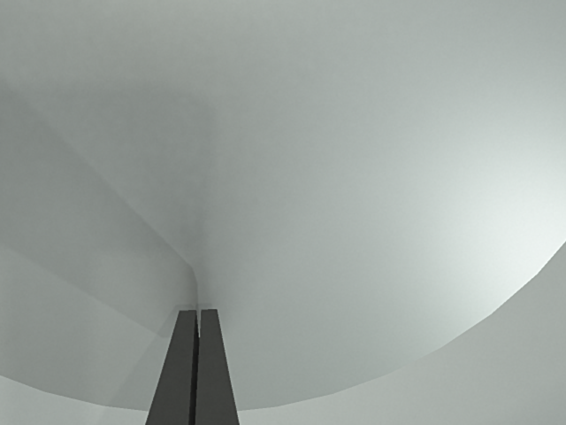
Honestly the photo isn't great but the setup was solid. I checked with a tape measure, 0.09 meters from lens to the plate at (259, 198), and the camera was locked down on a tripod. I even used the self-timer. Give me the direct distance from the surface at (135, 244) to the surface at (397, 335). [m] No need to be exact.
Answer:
0.04
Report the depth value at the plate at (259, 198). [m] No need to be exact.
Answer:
0.09
